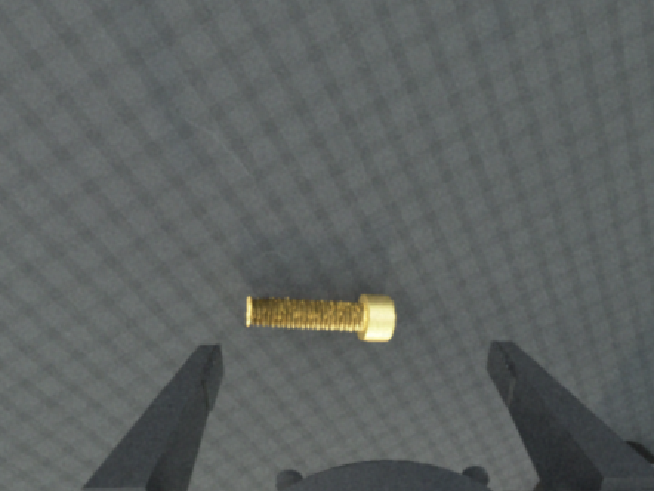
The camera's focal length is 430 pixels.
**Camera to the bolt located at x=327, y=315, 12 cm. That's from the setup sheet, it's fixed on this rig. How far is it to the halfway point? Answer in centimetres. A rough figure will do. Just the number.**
6

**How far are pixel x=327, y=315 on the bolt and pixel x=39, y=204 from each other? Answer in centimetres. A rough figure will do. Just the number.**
8

